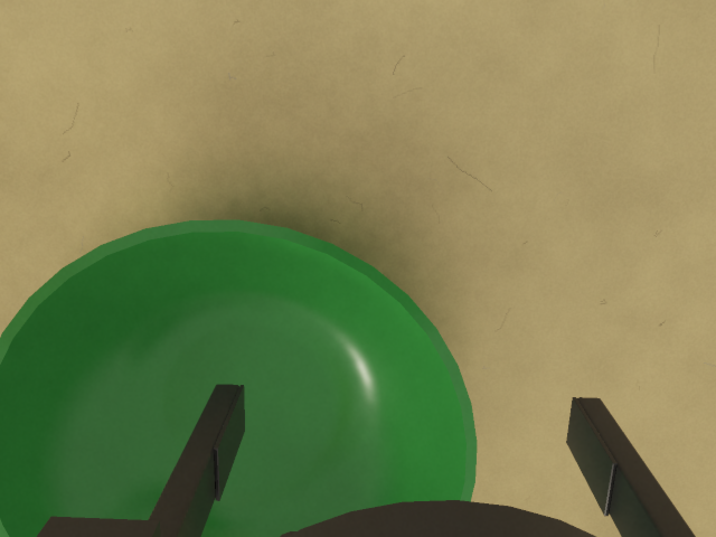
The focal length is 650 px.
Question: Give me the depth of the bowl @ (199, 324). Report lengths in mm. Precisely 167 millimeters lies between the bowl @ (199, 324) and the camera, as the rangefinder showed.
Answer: 167 millimeters

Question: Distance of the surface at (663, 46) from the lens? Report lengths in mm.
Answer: 157 millimeters

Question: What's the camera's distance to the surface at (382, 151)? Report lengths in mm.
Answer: 161 millimeters

